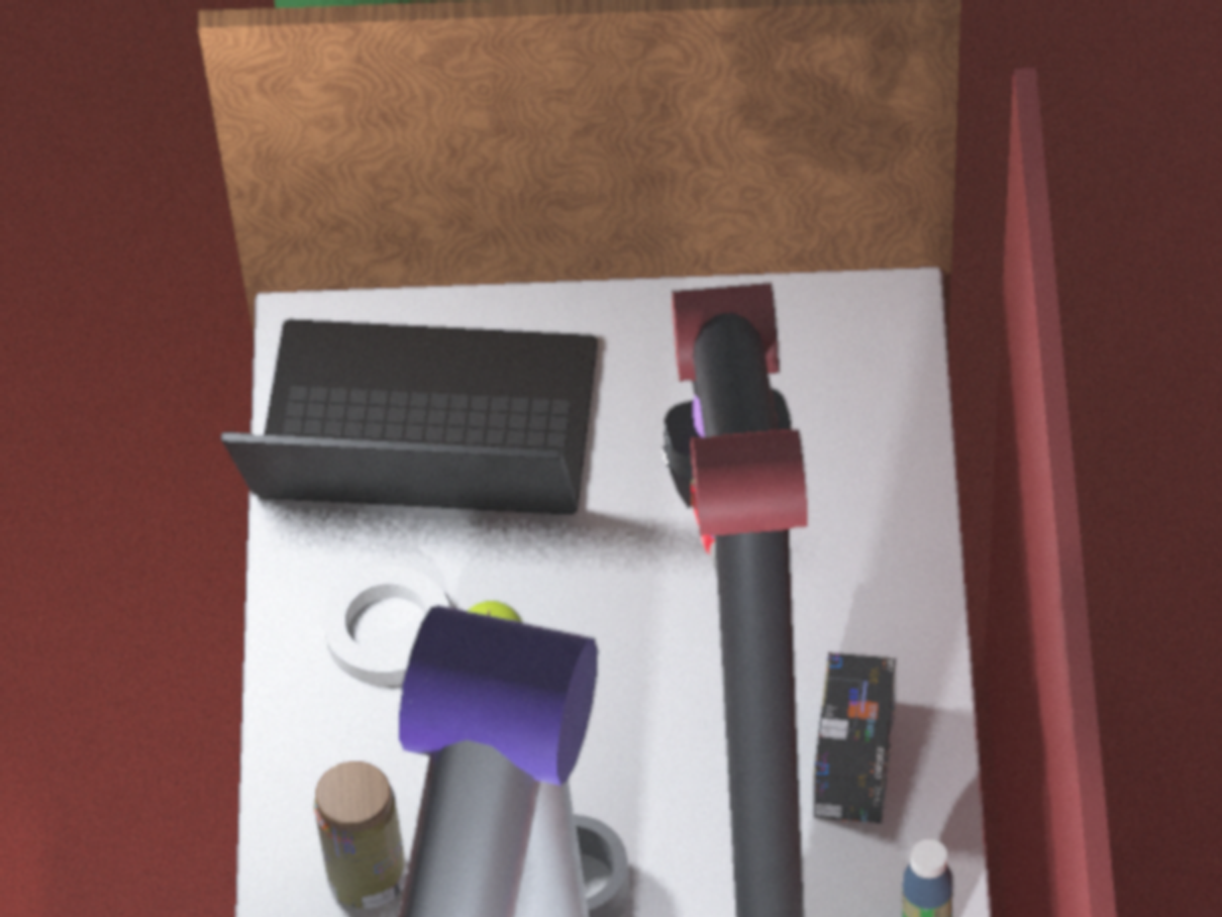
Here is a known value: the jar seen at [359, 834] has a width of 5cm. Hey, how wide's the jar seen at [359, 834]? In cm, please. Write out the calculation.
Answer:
True size = 5.0 cm (your figure)
There's nothing to calculate: the width is 5.0 cm.
